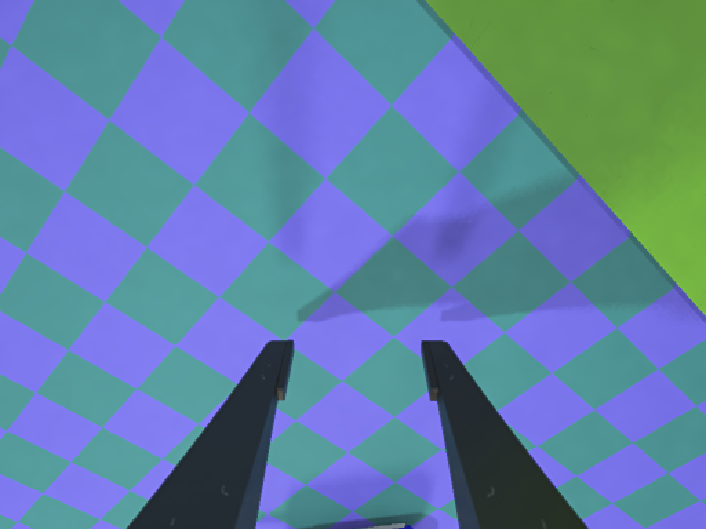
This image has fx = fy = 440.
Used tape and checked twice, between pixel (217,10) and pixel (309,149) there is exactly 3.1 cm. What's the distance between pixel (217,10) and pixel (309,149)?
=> 3.1 cm
